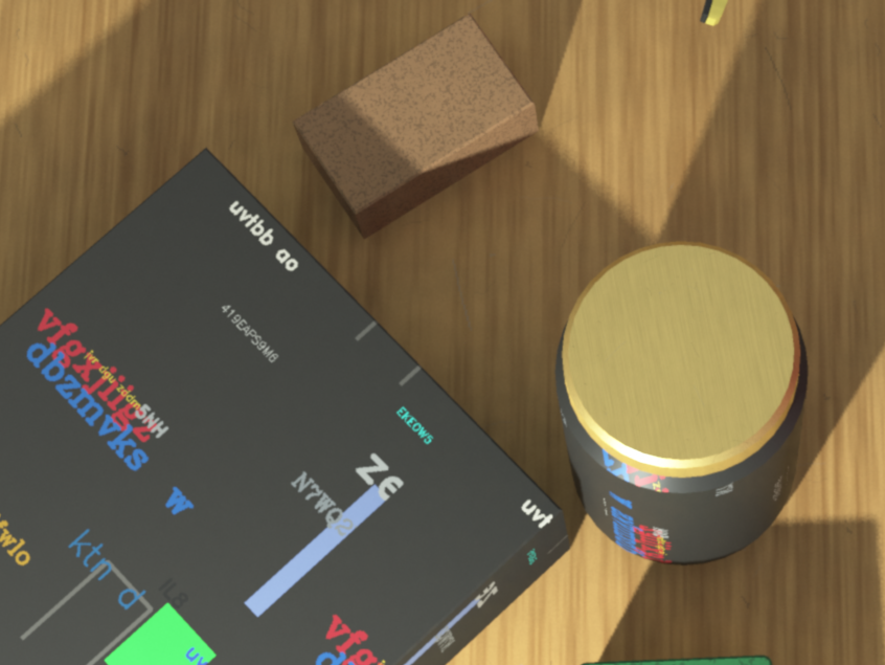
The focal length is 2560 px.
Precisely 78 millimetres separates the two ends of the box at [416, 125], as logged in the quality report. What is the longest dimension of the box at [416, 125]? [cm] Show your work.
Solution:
Real size = 7.8 cm (as stated)
Answer: 7.8 cm
